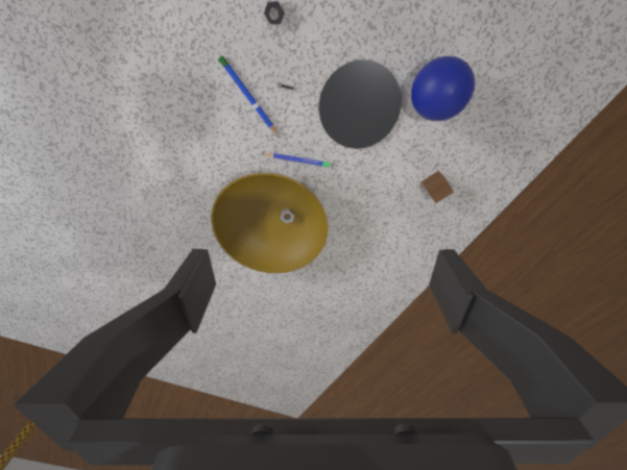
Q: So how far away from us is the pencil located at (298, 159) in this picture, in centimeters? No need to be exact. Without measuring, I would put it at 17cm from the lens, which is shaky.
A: 40cm
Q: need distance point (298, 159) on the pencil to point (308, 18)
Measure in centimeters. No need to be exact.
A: 16cm
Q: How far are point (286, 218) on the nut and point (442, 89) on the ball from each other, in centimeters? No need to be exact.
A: 27cm
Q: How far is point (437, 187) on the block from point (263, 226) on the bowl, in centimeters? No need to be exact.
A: 27cm
